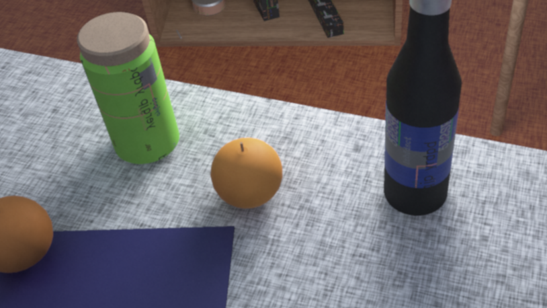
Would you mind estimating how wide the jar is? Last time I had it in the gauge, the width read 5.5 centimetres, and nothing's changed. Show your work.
Real size ≈ 5.5 cm (as stated)
No estimate is needed, so the answer is 5.5 cm.
